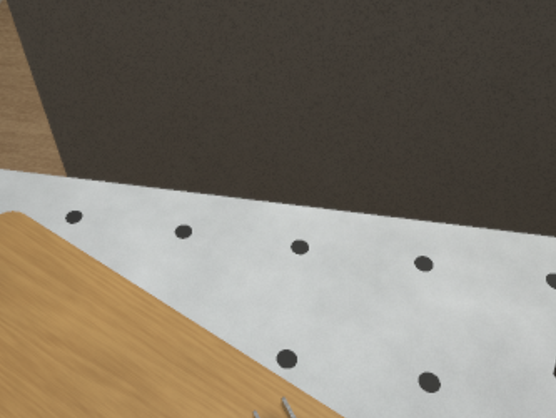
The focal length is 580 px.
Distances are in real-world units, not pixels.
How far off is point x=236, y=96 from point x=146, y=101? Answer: 103mm
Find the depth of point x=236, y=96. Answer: 614mm
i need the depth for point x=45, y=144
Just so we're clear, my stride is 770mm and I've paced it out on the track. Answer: 1200mm
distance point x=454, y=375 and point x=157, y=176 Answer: 536mm
